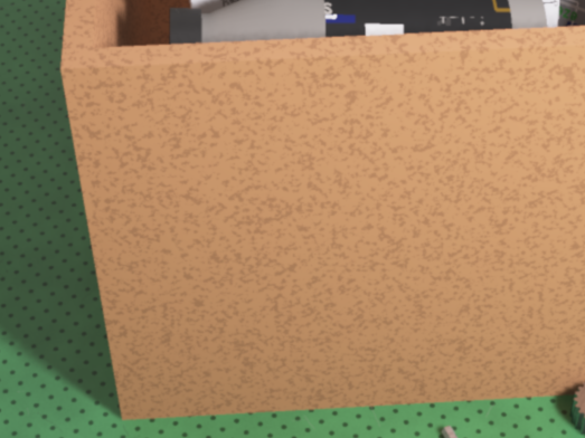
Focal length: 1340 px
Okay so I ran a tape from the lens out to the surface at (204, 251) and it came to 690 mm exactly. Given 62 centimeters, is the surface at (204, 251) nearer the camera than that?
No
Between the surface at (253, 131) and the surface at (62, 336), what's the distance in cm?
27 centimeters
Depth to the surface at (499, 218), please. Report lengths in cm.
68.5 centimeters
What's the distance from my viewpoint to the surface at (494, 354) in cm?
77.1 centimeters
